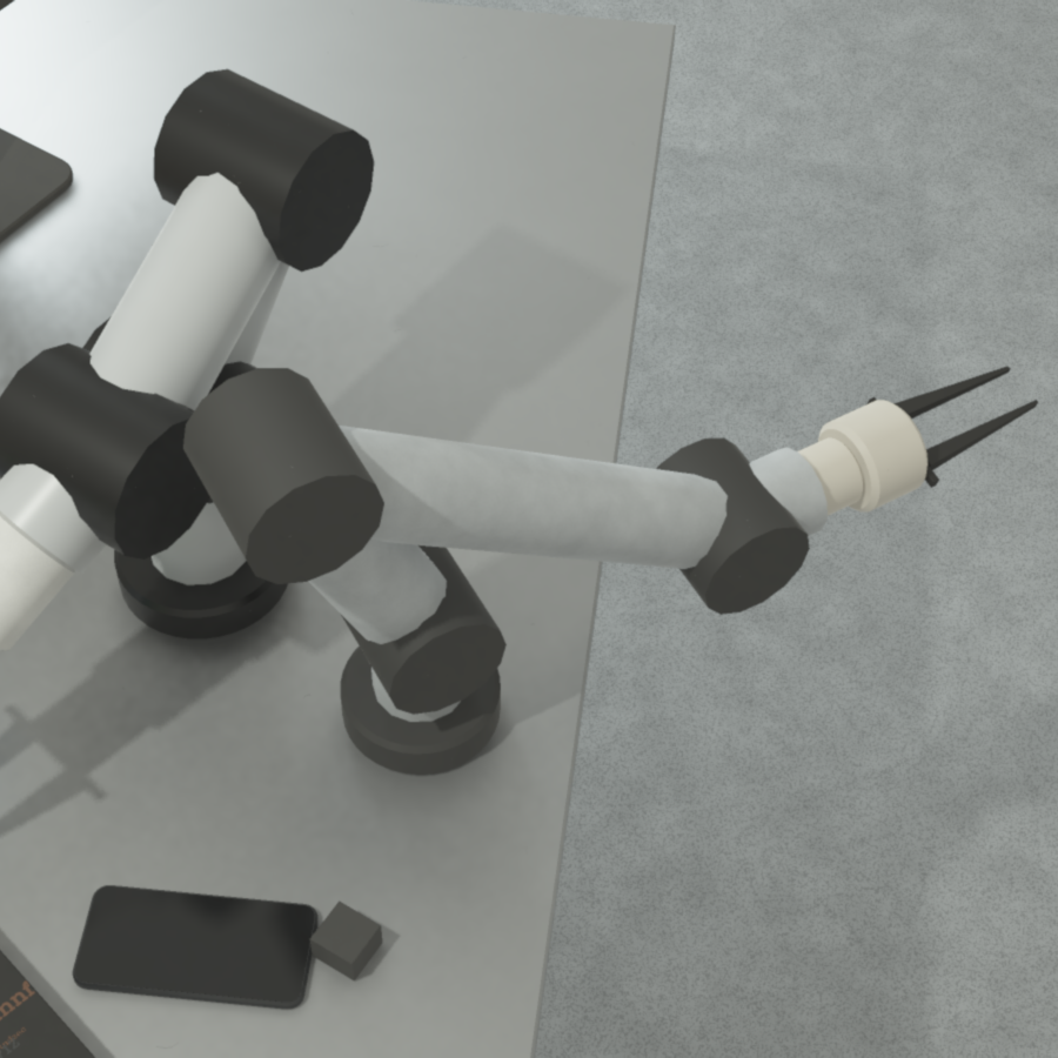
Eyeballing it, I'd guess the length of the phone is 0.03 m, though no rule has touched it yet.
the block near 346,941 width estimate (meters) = 0.04
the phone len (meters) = 0.15
